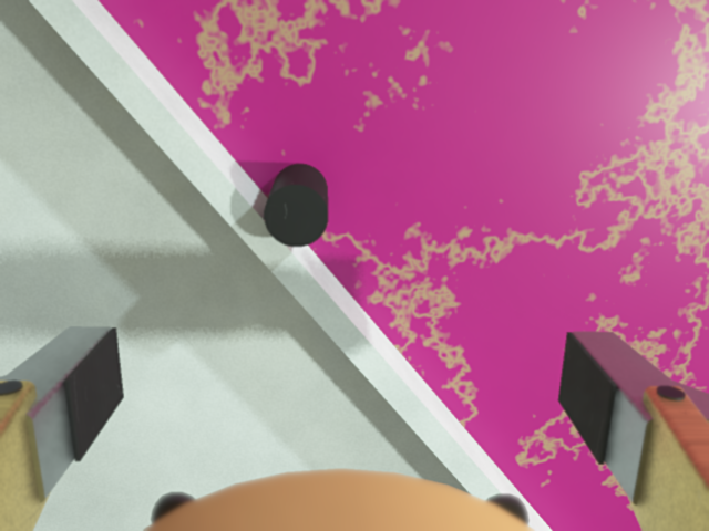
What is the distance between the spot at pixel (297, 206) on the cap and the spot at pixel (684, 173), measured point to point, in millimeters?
Roughly 120 mm.
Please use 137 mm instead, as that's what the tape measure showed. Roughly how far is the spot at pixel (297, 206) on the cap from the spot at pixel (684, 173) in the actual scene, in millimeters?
137 mm.
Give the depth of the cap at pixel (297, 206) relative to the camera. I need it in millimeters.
Roughly 175 mm.
